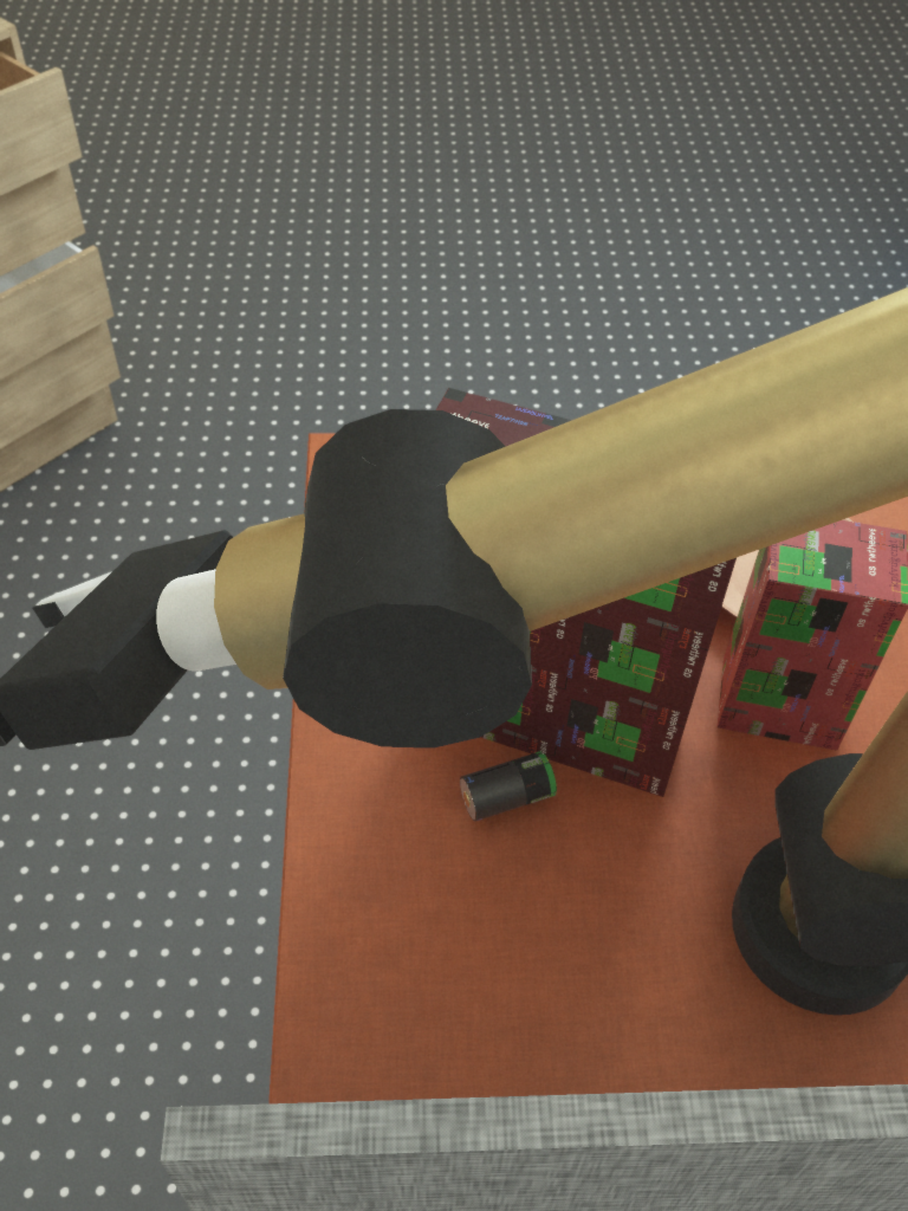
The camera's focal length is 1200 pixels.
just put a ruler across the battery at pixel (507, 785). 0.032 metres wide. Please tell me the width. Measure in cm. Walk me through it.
Real span = 3.2 cm, as given
There's nothing to calculate: the width is 3.2 cm.
